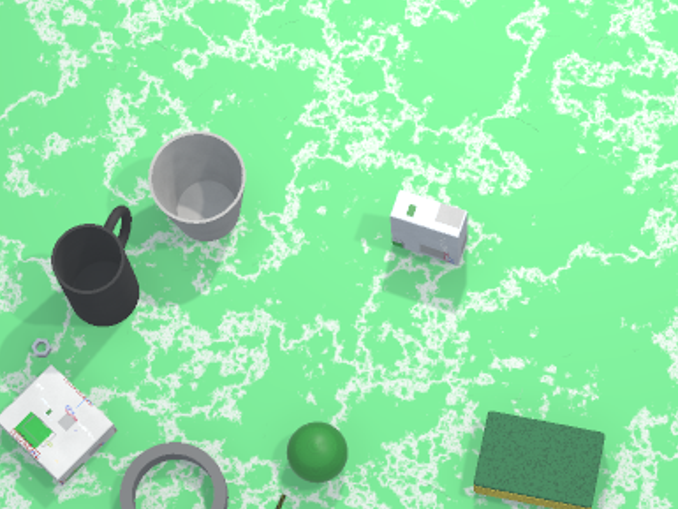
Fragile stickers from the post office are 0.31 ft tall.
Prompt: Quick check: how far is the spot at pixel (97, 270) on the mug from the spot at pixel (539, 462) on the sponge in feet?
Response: 1.5 ft

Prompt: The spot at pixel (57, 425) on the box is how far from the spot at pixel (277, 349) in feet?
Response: 0.7 ft

